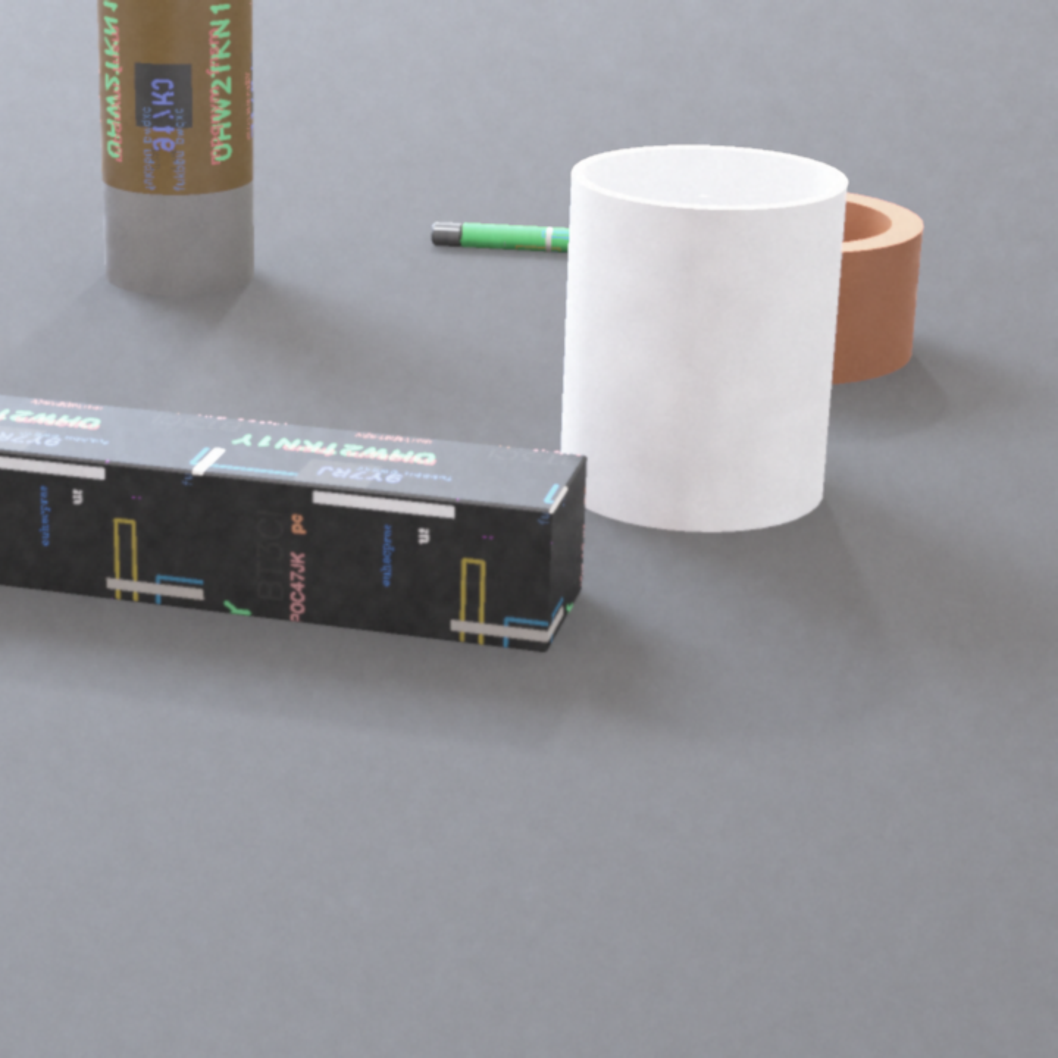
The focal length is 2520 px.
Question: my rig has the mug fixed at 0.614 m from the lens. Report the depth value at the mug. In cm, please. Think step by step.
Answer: Depth = 61.4 cm (your figure)
Answer: 61.4 cm
